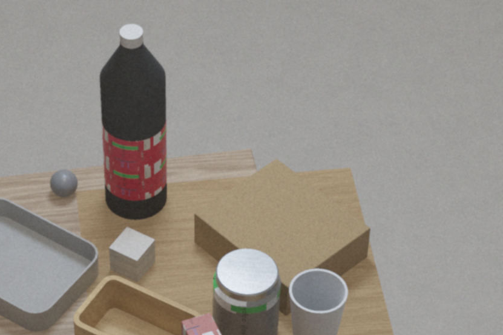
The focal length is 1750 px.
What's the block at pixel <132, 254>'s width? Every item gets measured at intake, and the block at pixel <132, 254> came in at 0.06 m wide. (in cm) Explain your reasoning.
Real size = 6.0 cm, as given
Answer: 6.0 cm
